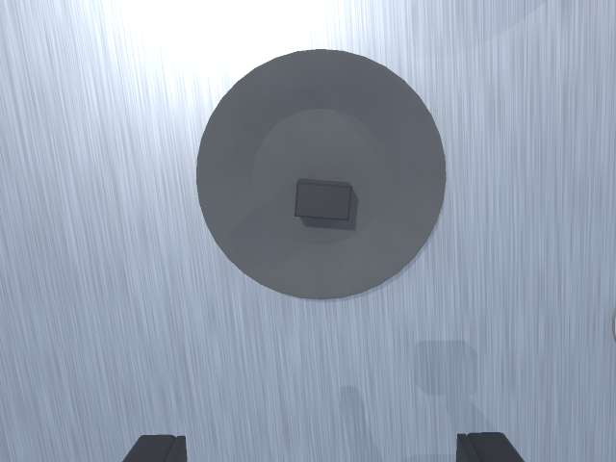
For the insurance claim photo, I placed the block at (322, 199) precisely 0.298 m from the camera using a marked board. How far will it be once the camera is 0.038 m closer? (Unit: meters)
Going by the figure you gave, it's 0.26 m.
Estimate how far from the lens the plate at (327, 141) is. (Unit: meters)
Along the camera's viewing axis, the plate at (327, 141) is 0.32 m out.
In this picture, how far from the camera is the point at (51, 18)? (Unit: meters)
The scene depth at the point at (51, 18) is 0.312 m.
